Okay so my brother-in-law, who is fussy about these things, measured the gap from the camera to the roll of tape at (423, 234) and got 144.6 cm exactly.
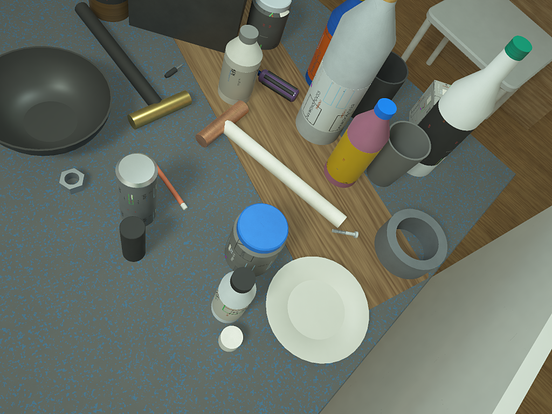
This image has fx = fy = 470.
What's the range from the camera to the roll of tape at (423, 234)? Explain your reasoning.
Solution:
Distance = 144.6 cm, as given
So the depth is 144.6 cm.
